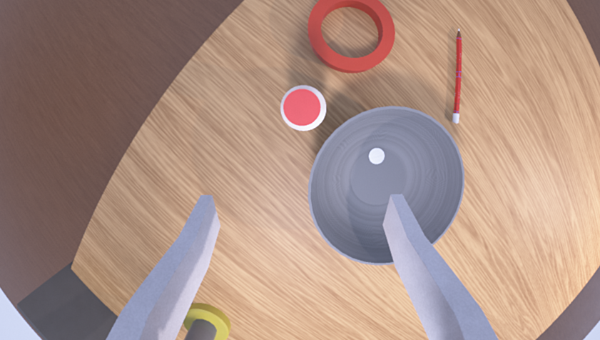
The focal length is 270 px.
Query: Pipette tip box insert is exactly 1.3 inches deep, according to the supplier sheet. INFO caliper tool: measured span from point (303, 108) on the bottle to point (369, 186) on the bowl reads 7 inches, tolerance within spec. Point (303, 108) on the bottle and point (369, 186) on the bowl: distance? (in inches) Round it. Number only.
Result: 7
